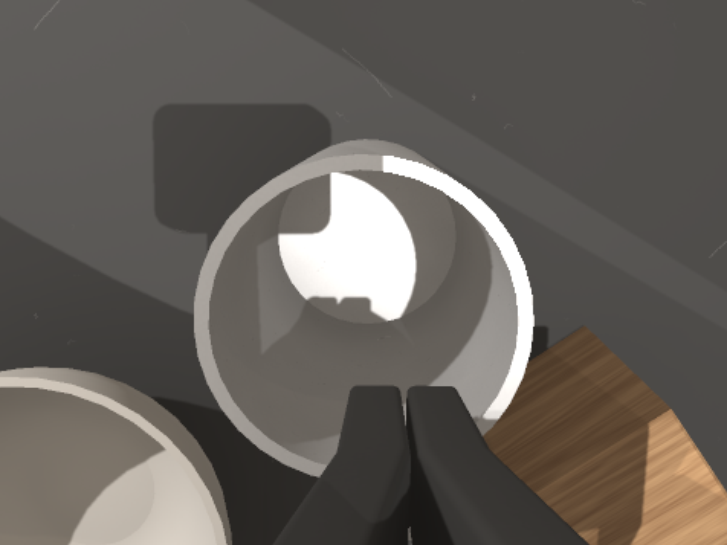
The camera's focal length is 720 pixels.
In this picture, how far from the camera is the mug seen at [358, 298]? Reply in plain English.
Looks like 25.2 cm.
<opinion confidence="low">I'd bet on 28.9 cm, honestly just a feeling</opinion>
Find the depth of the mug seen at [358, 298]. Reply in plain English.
The mug seen at [358, 298] sits about 25.2 cm away.
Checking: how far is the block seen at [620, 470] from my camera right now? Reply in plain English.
The block seen at [620, 470] sits about 18.6 cm away.
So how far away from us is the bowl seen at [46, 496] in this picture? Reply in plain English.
About 27 cm from the camera.
